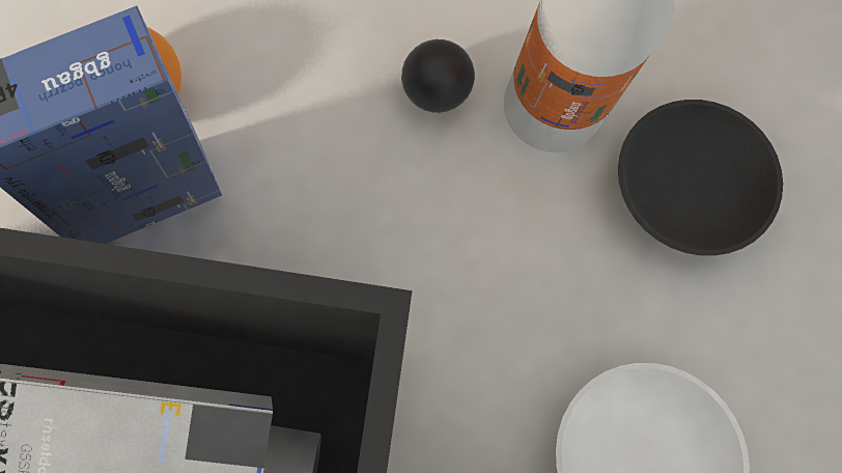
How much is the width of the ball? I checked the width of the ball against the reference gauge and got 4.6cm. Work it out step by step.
True span ≈ 4.6 cm (given)
Answer: 4.6 cm
